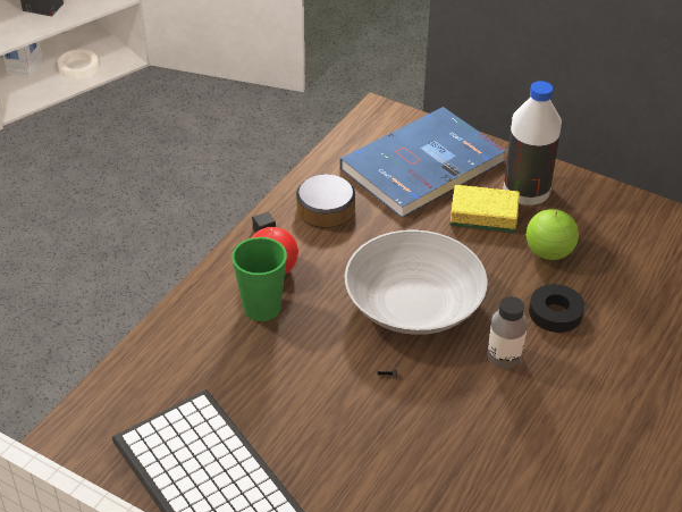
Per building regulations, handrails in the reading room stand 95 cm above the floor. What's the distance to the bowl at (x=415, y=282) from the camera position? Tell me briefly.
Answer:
It's about 163 cm away.
